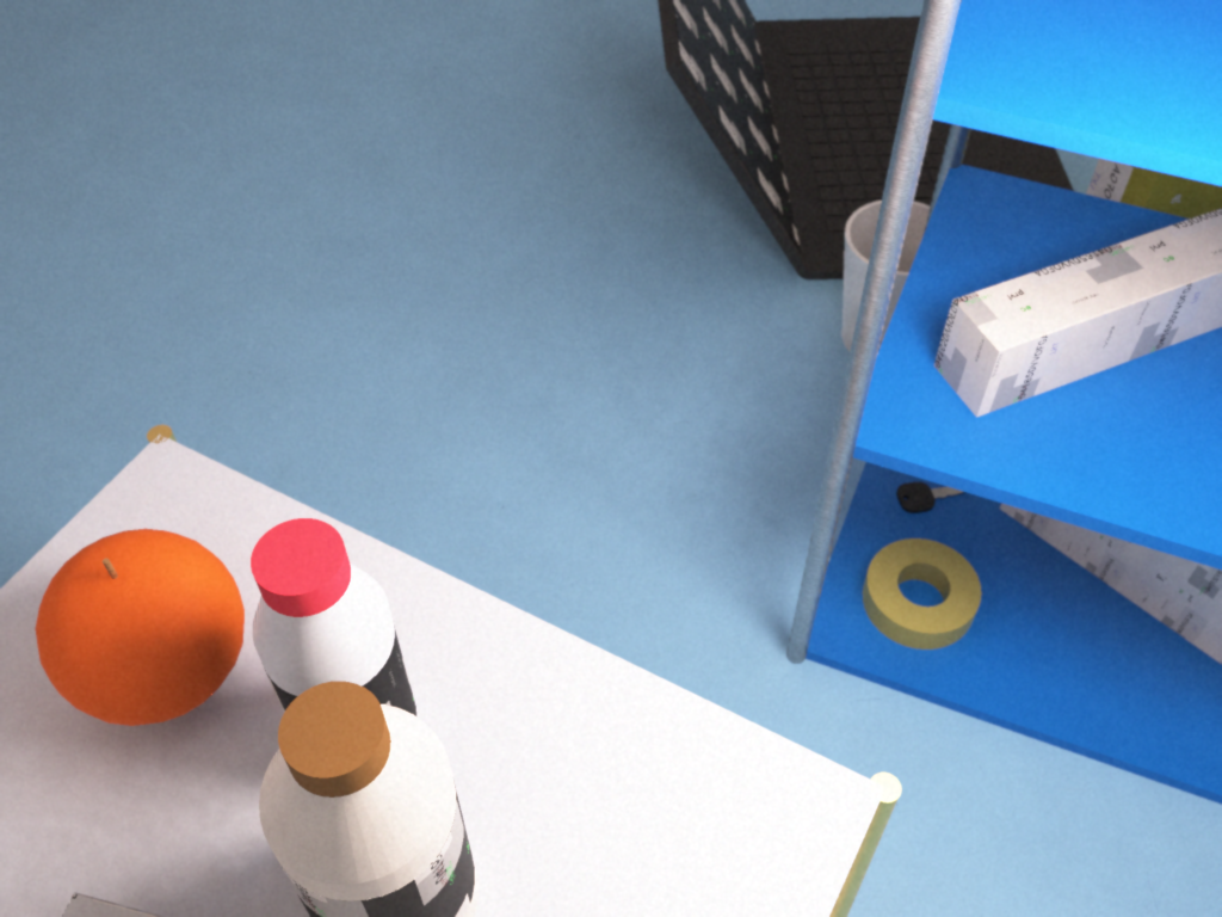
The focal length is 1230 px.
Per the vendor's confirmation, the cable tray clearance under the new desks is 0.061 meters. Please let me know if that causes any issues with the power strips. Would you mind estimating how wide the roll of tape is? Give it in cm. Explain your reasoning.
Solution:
Distance from the camera: about 74.4 cm
Opposite edges: (867, 576), (976, 612)
Apparent size = sqrt((976 - 867)^2 + (612 - 576)^2) = 115 px
True size = distance from the camera * apparent size / focal length = 74.4 * 115 / 1230 = 7.0 cm
